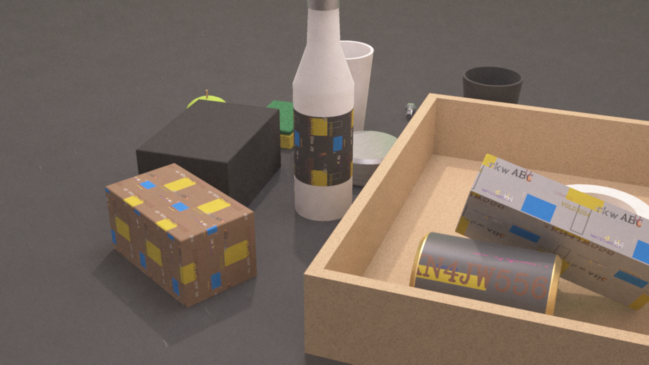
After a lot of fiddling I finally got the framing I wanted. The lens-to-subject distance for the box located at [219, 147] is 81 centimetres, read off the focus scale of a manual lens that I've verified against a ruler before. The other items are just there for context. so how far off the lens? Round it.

81 centimetres

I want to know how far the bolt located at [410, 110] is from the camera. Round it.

roughly 106 centimetres

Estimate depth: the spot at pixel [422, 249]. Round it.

roughly 64 centimetres

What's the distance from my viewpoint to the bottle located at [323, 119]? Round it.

roughly 77 centimetres

